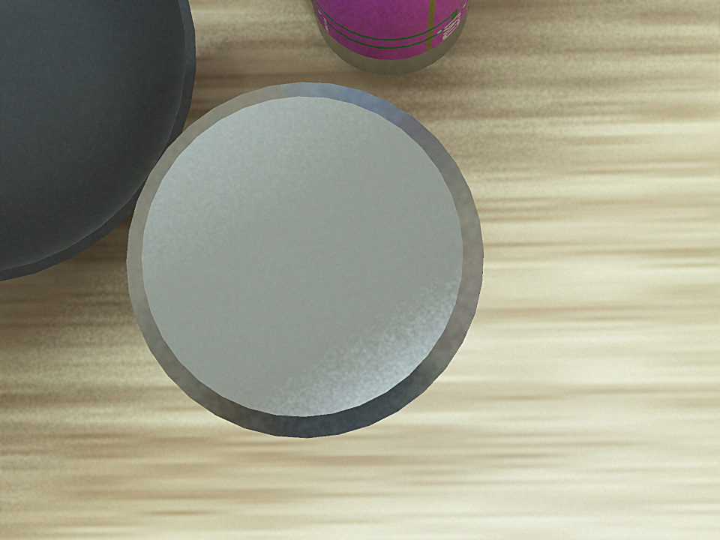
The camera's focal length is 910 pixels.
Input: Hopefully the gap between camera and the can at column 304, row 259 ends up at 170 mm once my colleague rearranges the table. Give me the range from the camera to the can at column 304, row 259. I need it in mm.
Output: 162 mm.
